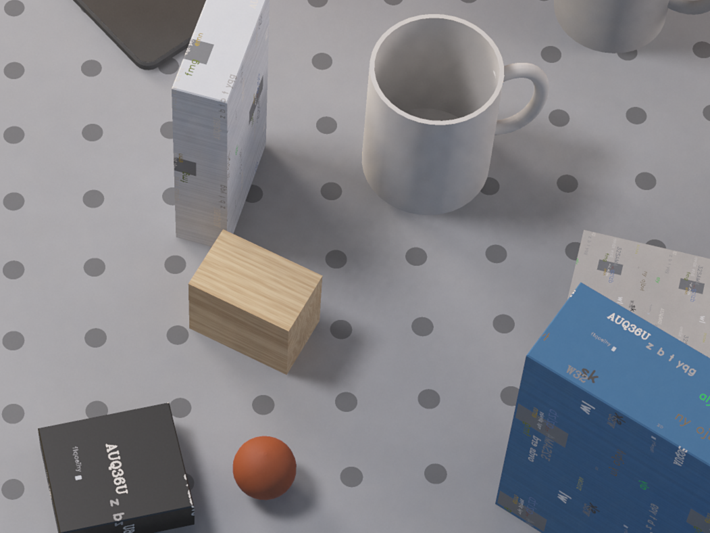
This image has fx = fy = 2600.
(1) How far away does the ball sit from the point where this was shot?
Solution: The ball is at a depth of 1.6m.
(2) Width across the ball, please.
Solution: Measured across, the ball comes to 0.04m.
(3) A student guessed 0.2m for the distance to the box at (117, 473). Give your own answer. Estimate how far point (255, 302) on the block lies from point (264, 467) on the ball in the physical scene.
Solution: Measured in 3D, the distance from point (264, 467) on the ball to point (255, 302) on the block is 0.11m.
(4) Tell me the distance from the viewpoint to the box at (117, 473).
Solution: The range from the camera to the box at (117, 473) is 1.6m.
